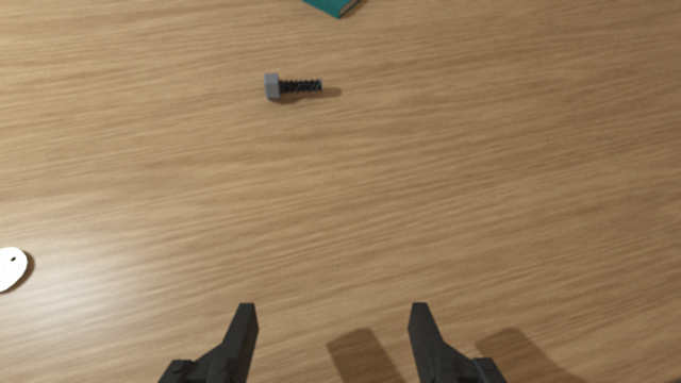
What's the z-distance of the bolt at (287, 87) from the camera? 24.4 cm from the camera.
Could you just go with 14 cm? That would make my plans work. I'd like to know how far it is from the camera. Estimated at 24.4 cm.
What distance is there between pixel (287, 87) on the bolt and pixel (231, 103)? ~4.8 cm
